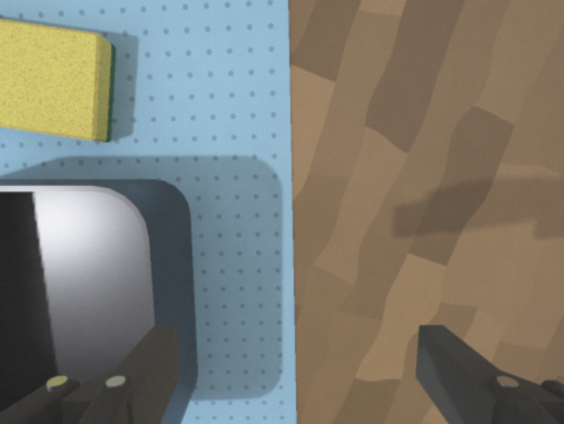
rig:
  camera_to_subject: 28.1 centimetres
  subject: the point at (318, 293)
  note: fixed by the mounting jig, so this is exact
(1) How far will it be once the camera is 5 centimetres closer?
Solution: 23.1 centimetres
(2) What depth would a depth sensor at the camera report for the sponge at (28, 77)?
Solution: 23.3 centimetres
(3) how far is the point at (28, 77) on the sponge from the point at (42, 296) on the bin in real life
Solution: 16.8 centimetres
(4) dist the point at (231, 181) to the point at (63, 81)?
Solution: 13 centimetres
